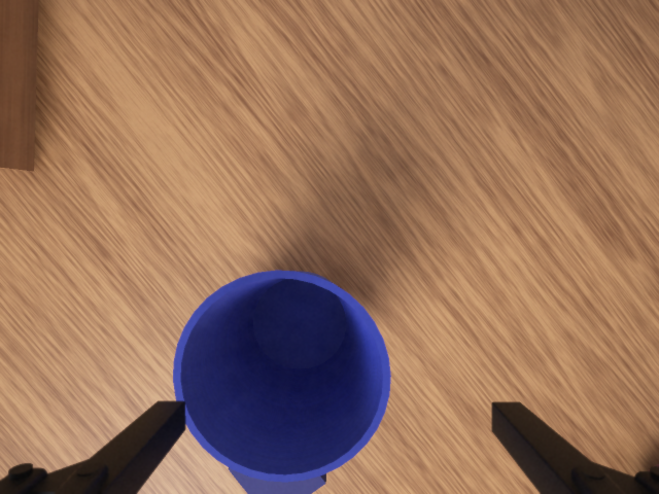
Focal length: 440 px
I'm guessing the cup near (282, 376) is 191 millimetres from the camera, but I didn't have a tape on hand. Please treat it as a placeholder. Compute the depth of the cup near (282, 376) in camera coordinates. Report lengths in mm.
239 mm

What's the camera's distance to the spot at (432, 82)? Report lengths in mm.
238 mm

